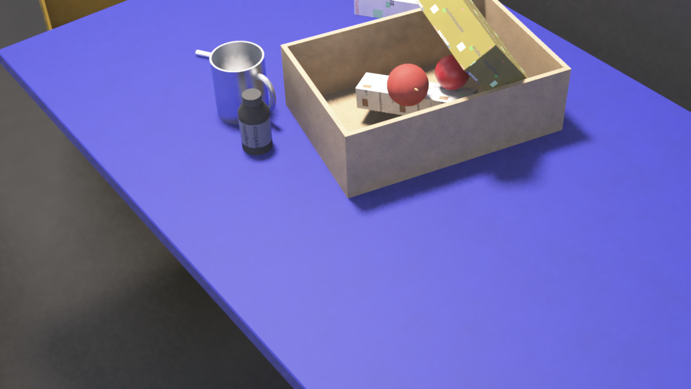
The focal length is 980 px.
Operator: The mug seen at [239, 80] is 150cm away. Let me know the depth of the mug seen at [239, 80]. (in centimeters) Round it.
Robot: 150cm
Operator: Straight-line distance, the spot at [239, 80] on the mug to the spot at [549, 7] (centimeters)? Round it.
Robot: 70cm
